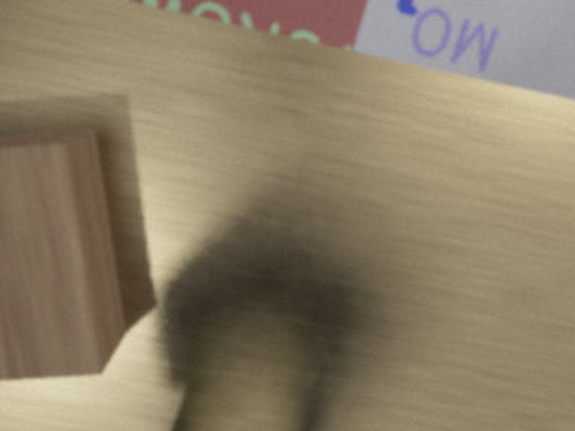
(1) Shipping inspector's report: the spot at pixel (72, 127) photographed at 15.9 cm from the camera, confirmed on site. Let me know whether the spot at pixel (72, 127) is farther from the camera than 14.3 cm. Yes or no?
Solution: Yes
